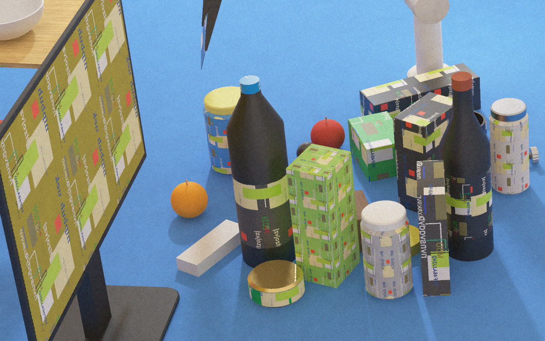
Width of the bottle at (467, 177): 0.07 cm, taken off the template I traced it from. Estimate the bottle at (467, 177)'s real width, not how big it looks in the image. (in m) It looks closer to 0.07 m, so I'd double-check that 0.07 cm.
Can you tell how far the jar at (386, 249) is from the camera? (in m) 2.33 m
